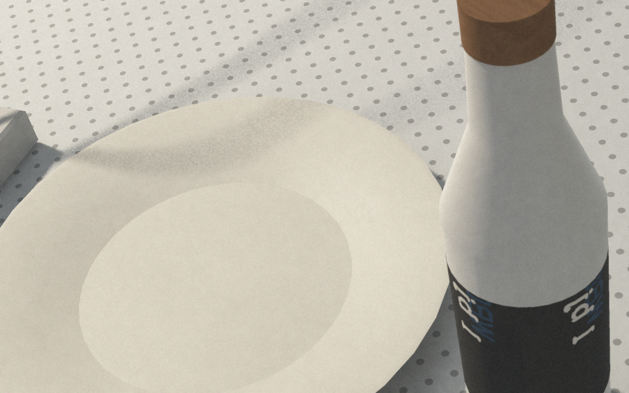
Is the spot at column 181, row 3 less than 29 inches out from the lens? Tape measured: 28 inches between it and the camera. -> yes
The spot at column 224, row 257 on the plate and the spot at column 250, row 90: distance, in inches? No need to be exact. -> about 5 inches
